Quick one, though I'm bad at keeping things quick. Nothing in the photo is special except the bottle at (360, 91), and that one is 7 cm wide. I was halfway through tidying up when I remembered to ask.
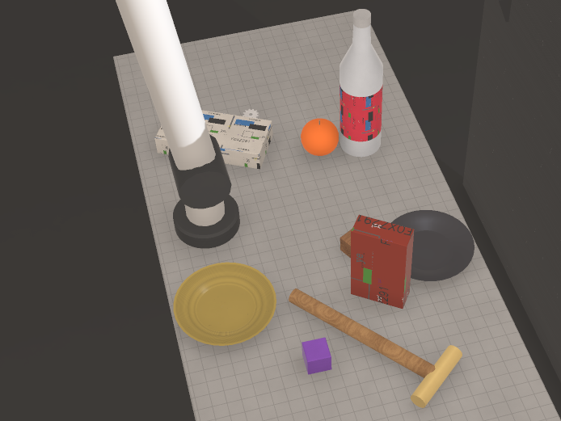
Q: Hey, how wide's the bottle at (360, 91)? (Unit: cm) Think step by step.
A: Real size ≈ 7.0 cm (given)
There's nothing to calculate: the width is 7.0 cm.
